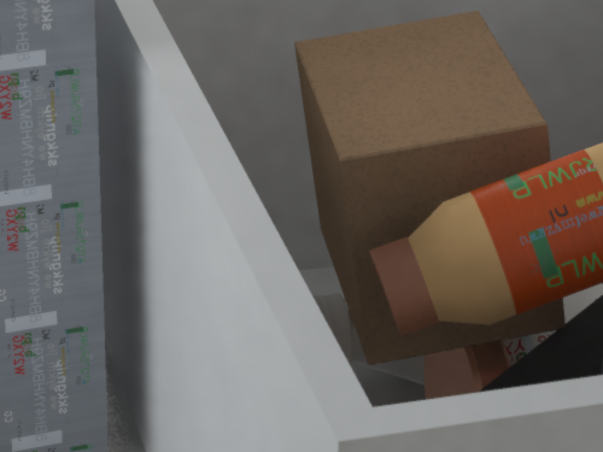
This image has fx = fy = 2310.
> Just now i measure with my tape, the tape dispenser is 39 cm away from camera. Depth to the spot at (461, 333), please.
79.8 cm
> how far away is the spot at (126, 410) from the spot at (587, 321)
20.4 cm
